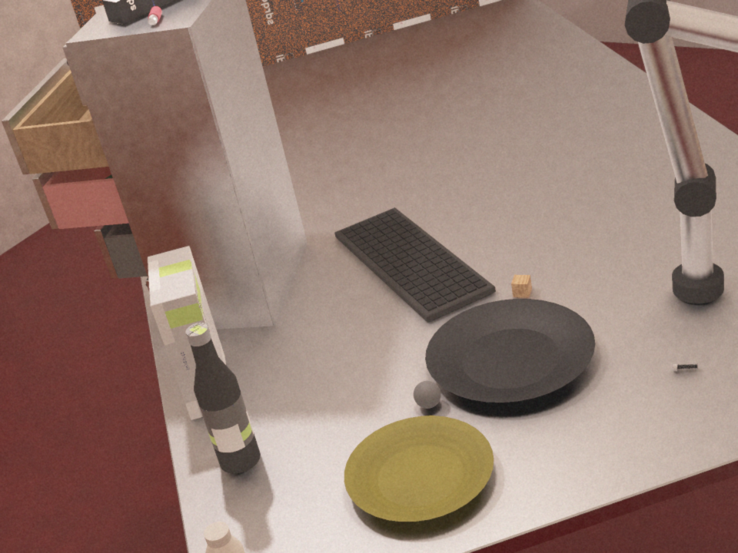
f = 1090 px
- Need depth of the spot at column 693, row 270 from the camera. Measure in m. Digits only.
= 1.6
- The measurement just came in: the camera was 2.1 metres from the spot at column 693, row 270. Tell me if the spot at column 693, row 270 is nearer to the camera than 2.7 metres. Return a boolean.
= True
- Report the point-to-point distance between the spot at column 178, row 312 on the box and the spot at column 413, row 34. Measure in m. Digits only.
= 2
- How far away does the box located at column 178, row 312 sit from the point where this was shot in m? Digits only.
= 2
